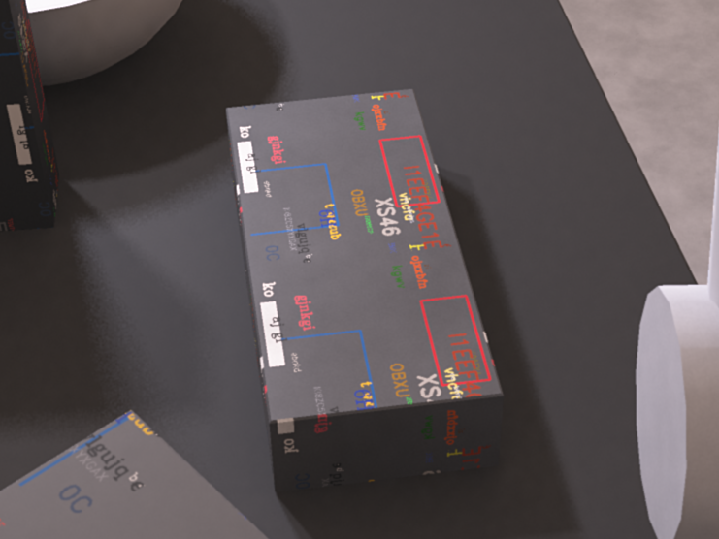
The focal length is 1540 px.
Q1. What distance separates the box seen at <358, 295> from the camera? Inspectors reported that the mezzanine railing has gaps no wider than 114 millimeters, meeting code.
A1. 594 millimeters

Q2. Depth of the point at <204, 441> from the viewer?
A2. 594 millimeters

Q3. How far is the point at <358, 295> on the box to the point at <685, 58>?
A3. 1755 millimeters

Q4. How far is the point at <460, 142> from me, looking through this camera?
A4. 729 millimeters

